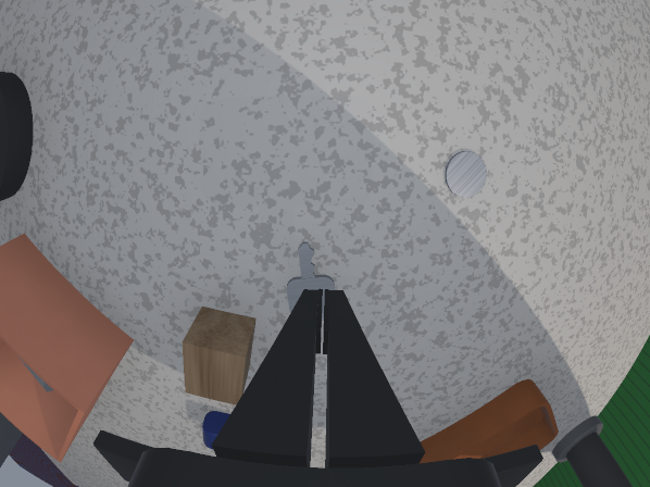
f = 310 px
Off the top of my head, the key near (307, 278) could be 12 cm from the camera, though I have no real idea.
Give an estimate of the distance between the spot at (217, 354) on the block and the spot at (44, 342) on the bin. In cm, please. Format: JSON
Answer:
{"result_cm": 11.5}
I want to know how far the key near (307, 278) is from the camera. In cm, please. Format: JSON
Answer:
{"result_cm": 16.6}
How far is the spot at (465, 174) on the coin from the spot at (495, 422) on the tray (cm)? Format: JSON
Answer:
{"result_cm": 20.8}
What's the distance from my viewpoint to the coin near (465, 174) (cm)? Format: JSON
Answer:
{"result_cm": 14.9}
